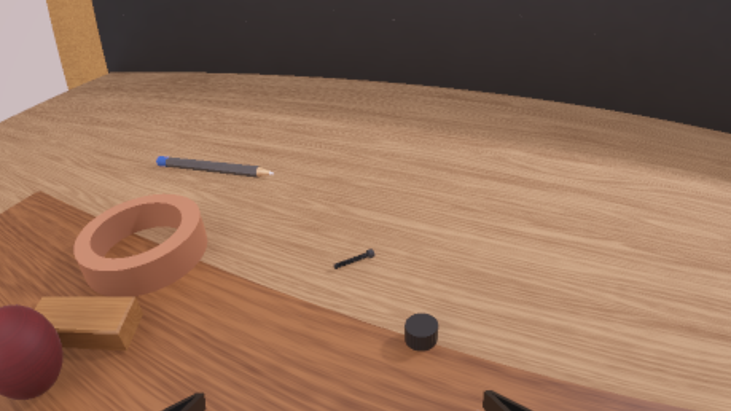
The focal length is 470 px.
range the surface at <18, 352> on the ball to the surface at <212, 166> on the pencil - 11.1 in
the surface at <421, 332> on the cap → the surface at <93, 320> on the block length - 7.7 in
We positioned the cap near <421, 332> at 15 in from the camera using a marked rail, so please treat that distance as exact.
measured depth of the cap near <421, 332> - 15 in
